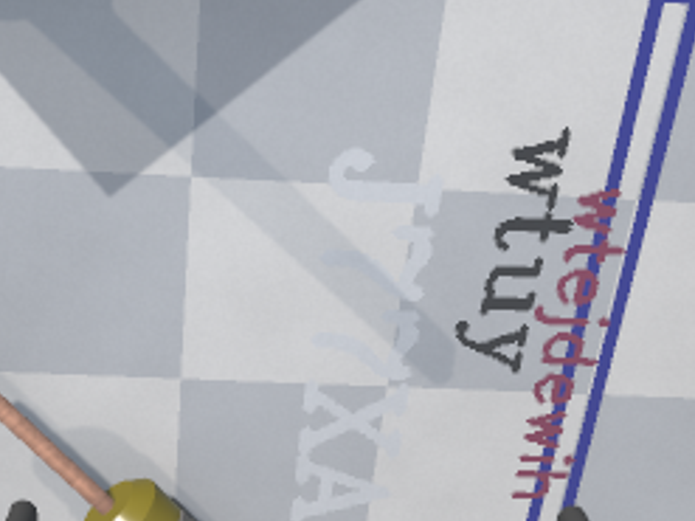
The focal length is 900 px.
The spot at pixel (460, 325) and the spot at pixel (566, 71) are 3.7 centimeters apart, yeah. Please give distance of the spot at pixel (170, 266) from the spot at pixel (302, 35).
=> around 3.5 centimeters
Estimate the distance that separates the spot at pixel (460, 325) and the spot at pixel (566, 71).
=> 3.7 centimeters
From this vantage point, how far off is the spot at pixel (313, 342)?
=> around 12.9 centimeters
